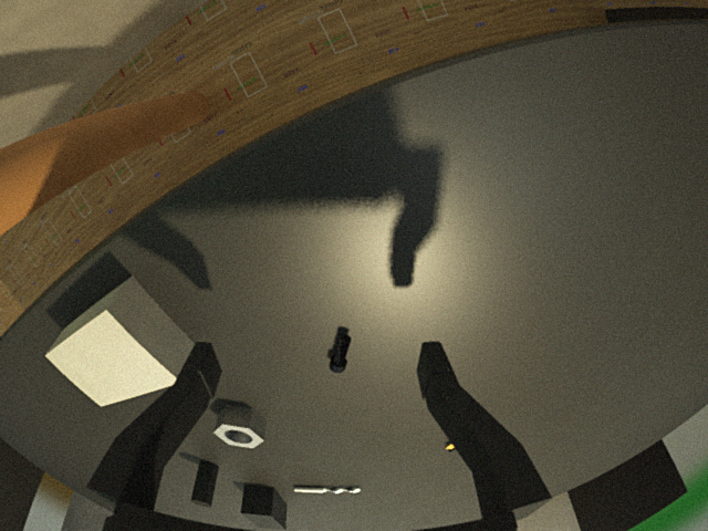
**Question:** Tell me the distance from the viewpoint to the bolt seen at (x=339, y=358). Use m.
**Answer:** 0.169 m

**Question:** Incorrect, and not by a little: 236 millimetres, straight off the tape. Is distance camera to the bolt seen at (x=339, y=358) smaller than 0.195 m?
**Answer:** nope

